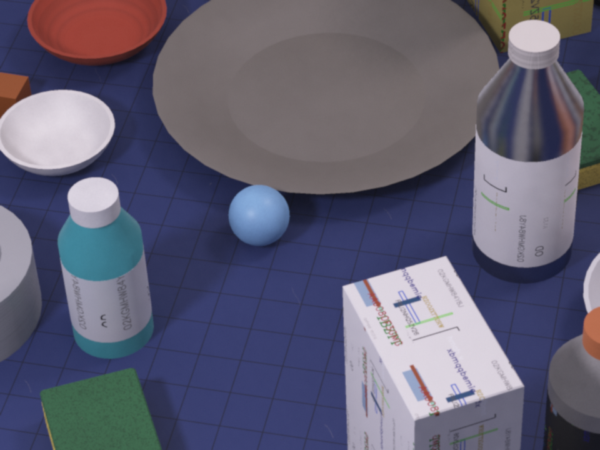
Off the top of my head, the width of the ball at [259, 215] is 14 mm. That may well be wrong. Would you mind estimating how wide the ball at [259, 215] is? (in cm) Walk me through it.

Depth ~ 126.6 cm
Edge pixels: (229, 215), (289, 215)
Apparent span = 289 - 229 = 60 px
Focal length ~ 1950 px
Real span = depth * apparent span / focal length = 126.6 * 60 / 1950 = 3.9 cm
